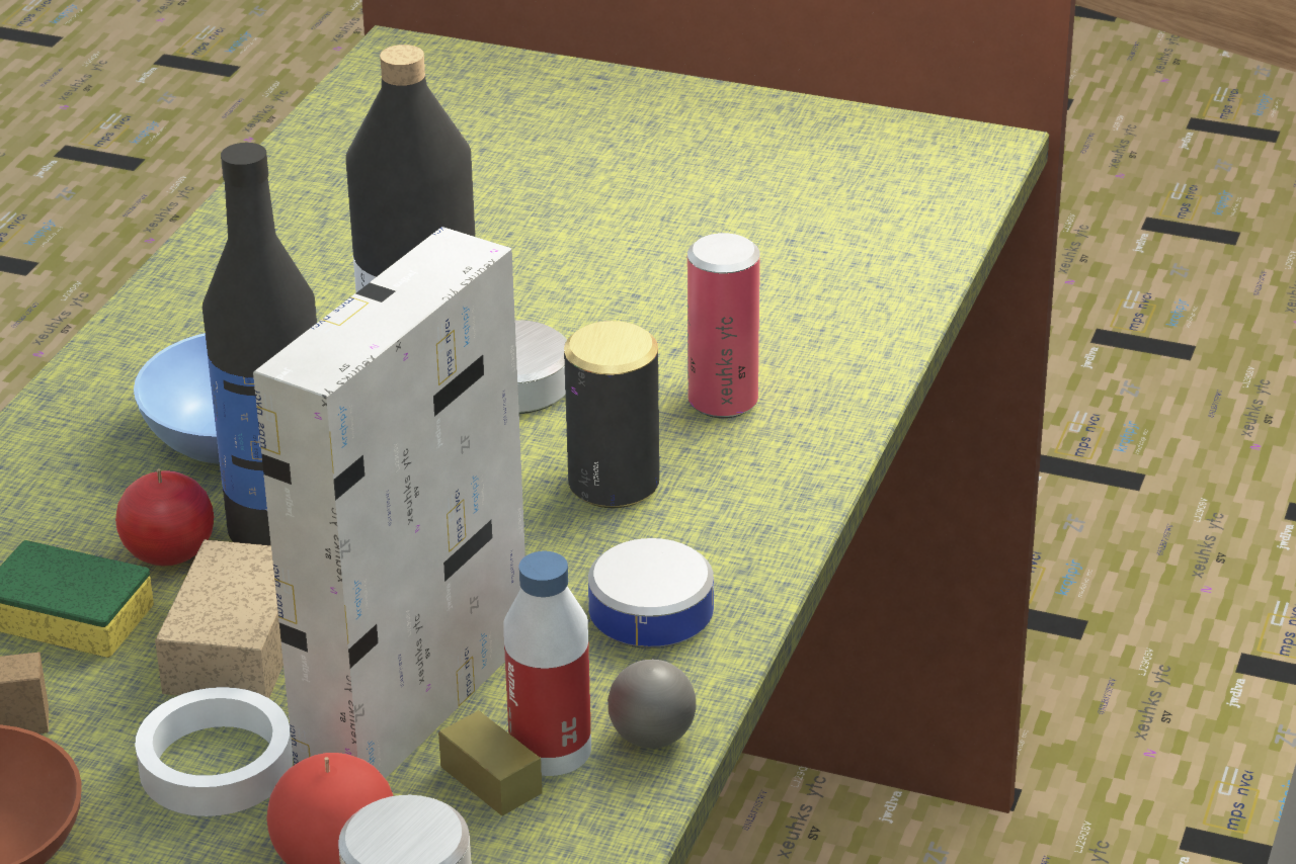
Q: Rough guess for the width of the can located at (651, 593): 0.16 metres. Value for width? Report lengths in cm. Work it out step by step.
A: Distance from the camera: about 198.8 cm
Edges: (588, 593), (713, 593)
Span in the image = 713 - 588 = 125 px
Focal length: about 2970 px
True span = distance from the camera * span in the image / focal length = 198.8 * 125 / 2970 = 8.4 cm
